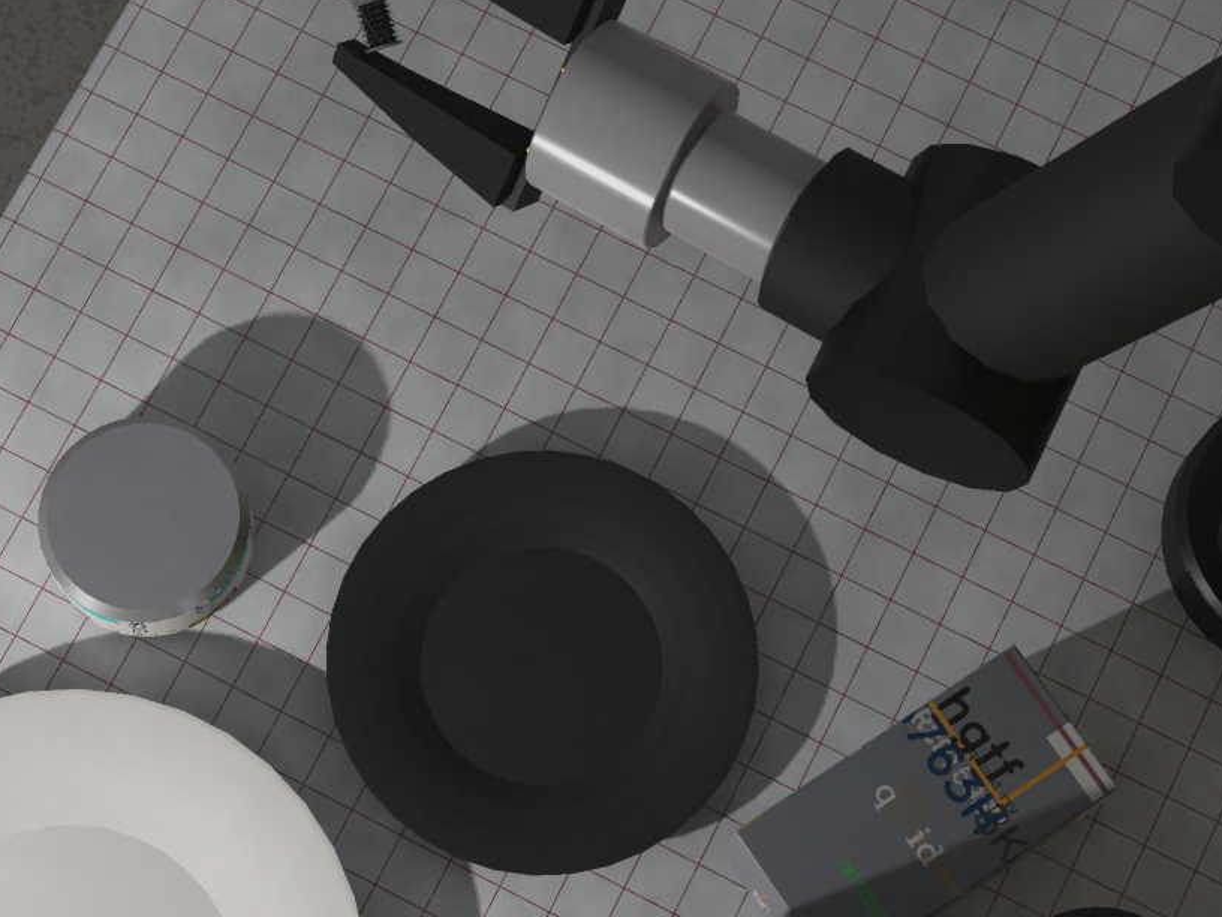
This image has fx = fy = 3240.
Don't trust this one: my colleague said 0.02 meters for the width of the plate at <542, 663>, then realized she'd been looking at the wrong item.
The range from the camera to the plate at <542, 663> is 1.3 meters.
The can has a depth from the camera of 1.29 meters.
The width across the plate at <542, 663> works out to 0.17 meters.
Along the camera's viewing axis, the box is 1.23 meters out.
